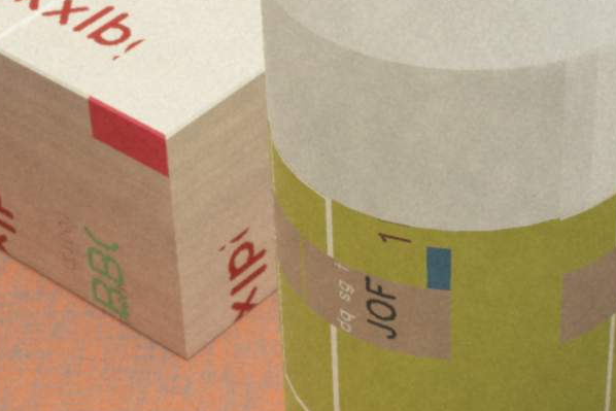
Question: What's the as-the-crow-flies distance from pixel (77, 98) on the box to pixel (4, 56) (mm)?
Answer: 27 mm

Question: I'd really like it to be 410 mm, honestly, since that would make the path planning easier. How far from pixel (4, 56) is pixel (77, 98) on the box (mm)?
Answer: 27 mm

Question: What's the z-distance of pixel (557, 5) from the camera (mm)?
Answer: 366 mm

